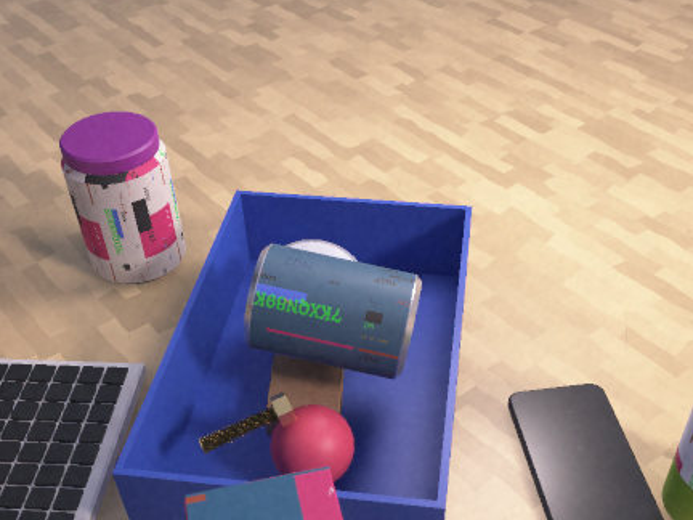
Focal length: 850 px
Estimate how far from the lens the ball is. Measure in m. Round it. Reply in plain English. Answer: The distance between the lens and the ball is 0.55 m.
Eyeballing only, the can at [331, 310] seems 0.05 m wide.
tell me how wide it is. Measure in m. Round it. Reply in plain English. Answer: Width-wise, the can at [331, 310] comes in at 0.07 m.
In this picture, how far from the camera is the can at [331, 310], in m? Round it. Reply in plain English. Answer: The distance from the camera to the can at [331, 310] is 0.55 m.
